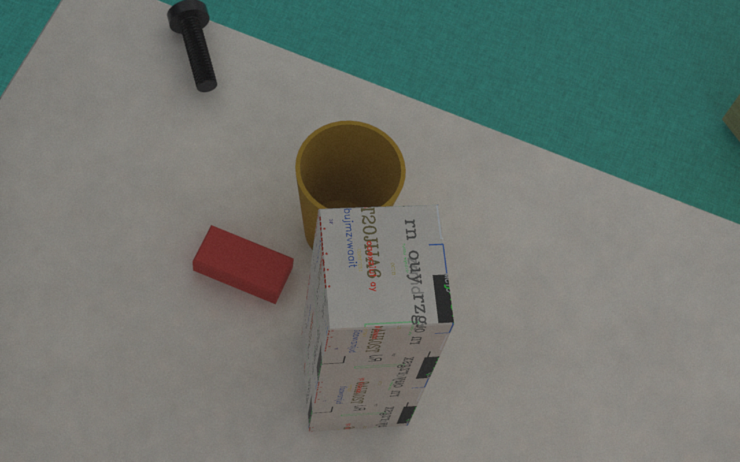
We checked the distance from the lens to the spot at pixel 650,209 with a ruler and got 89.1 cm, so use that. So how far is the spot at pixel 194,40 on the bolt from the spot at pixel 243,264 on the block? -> approx. 18.1 cm
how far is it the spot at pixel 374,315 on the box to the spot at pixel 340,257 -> approx. 3.6 cm
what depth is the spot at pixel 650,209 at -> 89.1 cm
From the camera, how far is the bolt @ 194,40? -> approx. 88.7 cm
